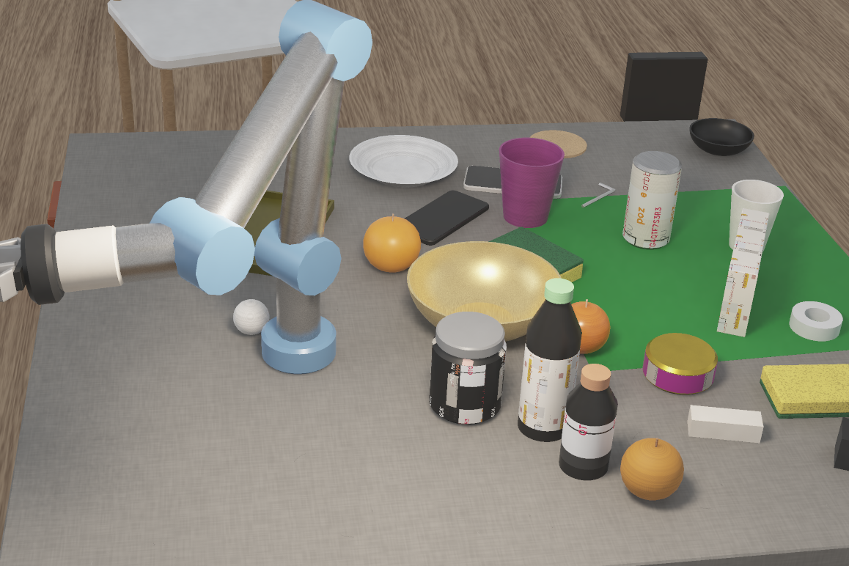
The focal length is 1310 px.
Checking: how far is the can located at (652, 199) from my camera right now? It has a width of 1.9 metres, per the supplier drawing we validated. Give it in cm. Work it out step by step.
1.9 metres can't be right, so I'll go by the picture.
Physical span: about 6.5 cm
Opposite edges: (627, 196), (675, 203)
Span in the image = sqrt((675 - 627)^2 + (203 - 196)^2) = 49 px
Distance from the camera = focal length * physical span / span in the image = 1310 * 6.5 / 49 = 173.8 cm
